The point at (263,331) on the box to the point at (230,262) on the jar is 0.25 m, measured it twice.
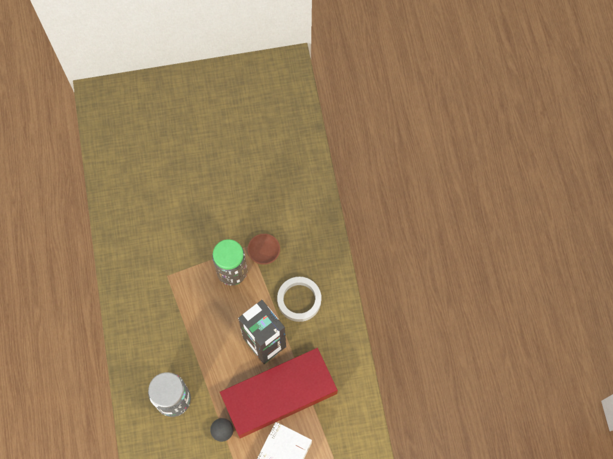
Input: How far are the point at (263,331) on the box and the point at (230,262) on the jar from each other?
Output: 0.25 m
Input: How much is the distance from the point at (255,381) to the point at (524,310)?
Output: 1.66 m
